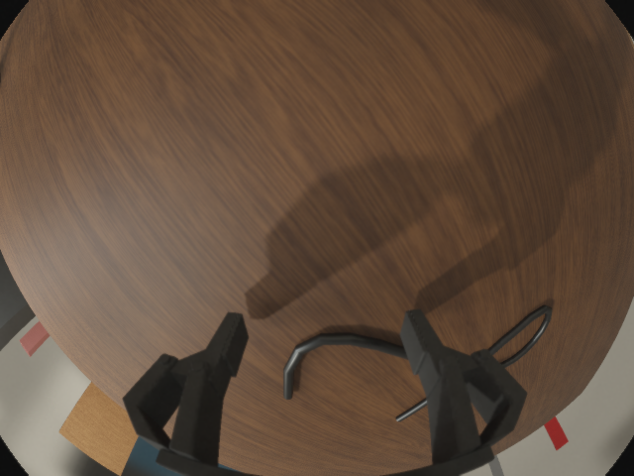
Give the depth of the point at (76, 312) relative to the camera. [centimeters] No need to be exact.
12cm from the camera.

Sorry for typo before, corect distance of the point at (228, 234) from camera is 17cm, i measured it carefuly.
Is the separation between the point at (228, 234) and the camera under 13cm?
no

